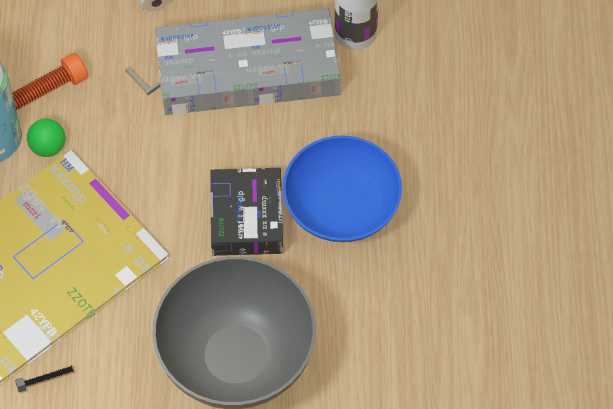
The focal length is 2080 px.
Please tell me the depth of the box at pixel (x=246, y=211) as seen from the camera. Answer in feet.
Close to 6.8 feet.
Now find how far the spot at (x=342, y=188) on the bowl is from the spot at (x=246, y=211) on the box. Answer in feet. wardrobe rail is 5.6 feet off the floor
approx 0.4 feet
